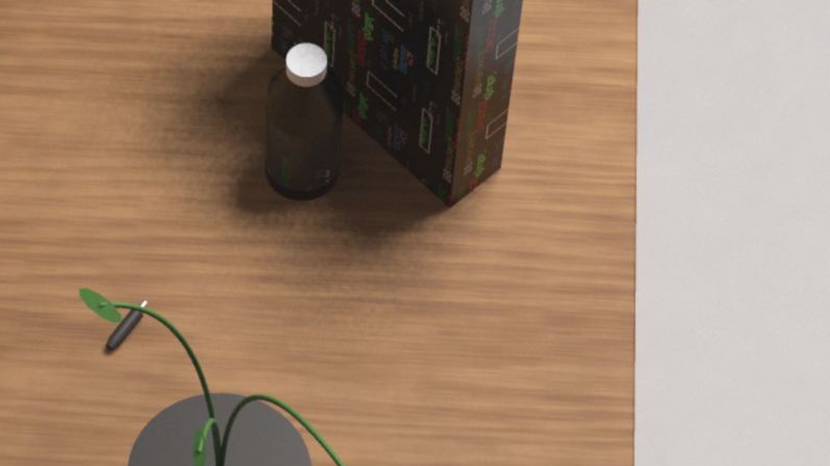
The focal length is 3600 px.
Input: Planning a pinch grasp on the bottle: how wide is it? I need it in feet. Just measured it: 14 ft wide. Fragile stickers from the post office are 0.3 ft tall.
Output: It looks closer to 0.2 ft, so I'd double-check that 14 ft.
